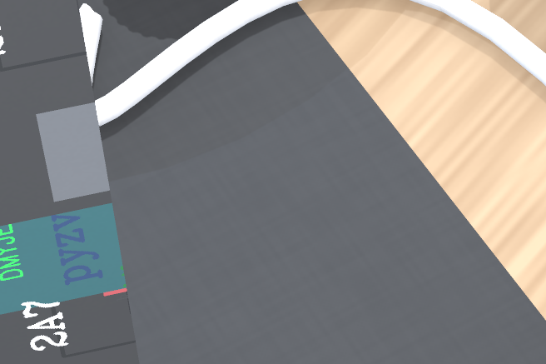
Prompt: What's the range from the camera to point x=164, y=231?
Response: 50.7 cm

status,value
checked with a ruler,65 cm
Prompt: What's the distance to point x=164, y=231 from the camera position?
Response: 65 cm

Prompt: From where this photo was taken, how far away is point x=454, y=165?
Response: 66.1 cm

